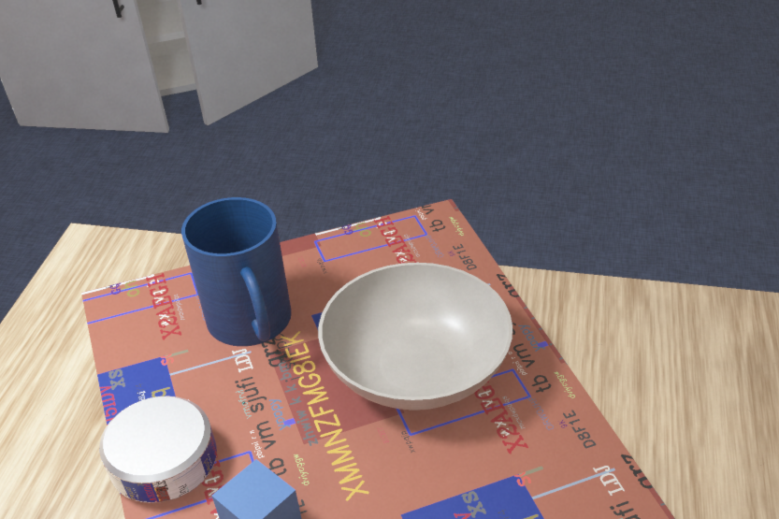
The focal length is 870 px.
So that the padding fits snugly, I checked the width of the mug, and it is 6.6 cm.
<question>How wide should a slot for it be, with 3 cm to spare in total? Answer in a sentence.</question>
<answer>Going by the figure you gave, it's 9.6 cm.</answer>
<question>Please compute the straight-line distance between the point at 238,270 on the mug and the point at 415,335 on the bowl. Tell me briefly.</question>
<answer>14.7 cm</answer>
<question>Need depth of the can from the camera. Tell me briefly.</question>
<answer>58.1 cm from the camera.</answer>
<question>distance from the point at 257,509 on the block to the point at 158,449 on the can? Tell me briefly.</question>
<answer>Straight line: 9.1 cm.</answer>
